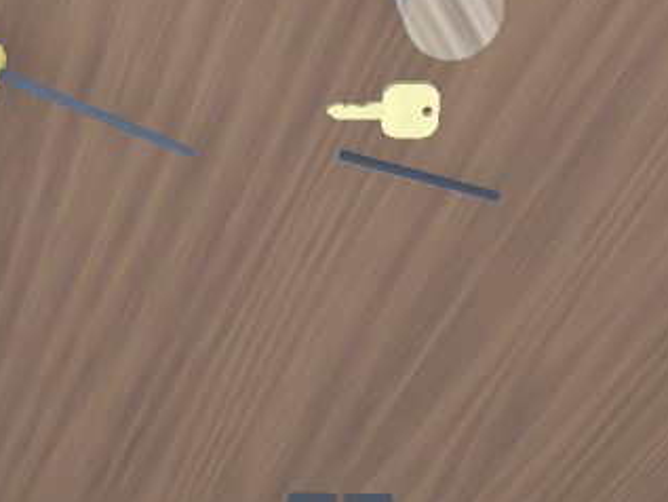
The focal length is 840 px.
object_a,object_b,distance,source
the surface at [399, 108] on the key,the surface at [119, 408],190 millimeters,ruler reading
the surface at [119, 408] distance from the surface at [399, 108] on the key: 190 millimeters
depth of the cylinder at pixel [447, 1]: 255 millimeters
